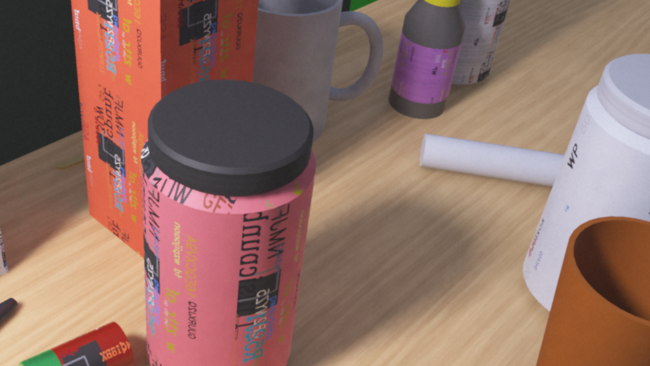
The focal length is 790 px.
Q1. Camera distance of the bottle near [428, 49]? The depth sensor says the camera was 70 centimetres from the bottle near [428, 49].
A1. 70 centimetres.

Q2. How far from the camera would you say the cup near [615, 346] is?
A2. 41.3 centimetres.

